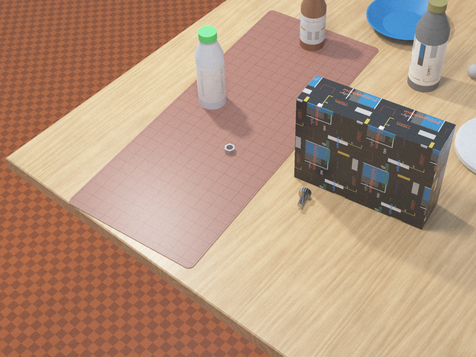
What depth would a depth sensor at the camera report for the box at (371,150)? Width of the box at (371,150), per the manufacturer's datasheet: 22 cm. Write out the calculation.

Real size = 22.0 cm (from the question)
Opposite edges: (295, 126), (442, 178)
Apparent size = √((442 - 295)² + (178 - 126)²) = 156 px
Focal length ≈ 770 px
Distance = focal length · real size / apparent size = 770 · 22.0 / 156 = 108.6 cm
